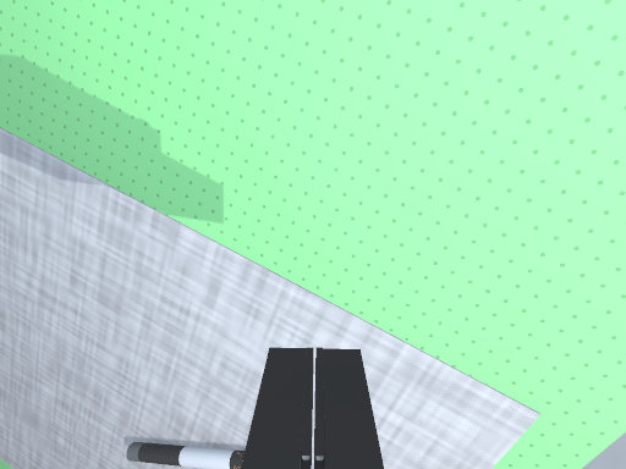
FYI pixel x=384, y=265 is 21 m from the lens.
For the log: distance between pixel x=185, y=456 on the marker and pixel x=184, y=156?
Straight line: 23.2 centimeters.
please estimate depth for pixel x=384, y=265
About 21.4 centimeters, going by the photo. Is 21 m a typo?
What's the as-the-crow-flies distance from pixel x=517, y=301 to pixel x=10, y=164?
About 34.5 centimeters, straight-line.
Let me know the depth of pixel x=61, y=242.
Its depth is about 29.1 centimeters.
